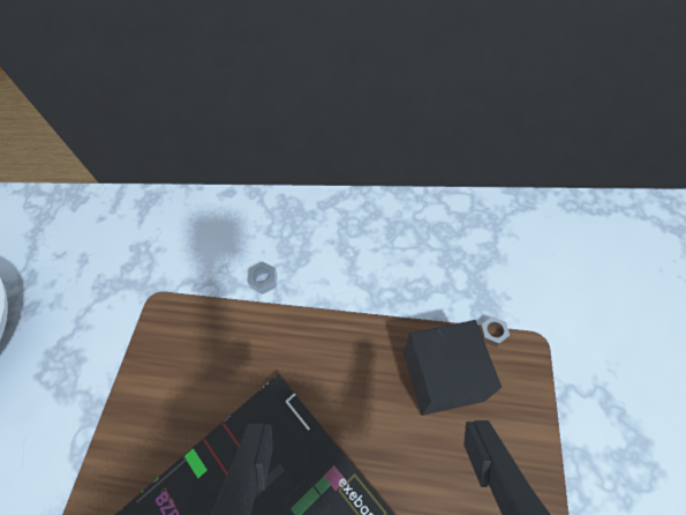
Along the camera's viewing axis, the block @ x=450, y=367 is 23cm out.
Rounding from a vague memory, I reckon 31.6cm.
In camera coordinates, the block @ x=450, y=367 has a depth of 23cm.
